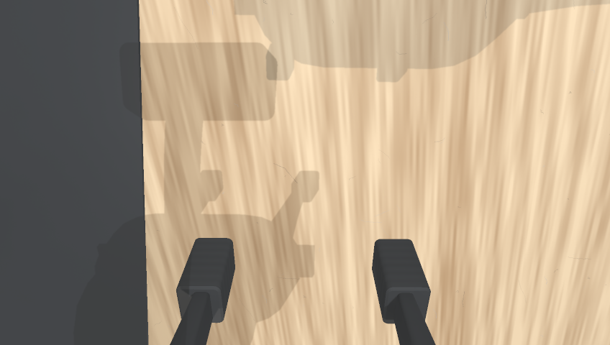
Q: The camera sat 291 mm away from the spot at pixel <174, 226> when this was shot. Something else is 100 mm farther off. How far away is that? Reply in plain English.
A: That would be 391 mm.
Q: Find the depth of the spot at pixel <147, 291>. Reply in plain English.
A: It's 317 mm away.
